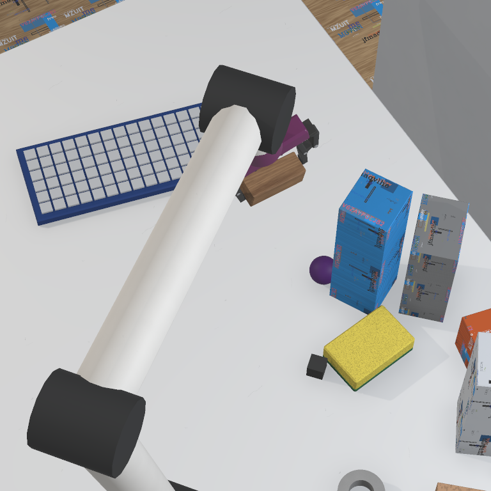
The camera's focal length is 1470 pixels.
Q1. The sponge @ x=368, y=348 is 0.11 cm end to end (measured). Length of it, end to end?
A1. About 0.11 meters, going by the photo. Is 0.11 cm a typo?

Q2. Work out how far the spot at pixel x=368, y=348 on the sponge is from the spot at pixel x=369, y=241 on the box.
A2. 0.17 meters

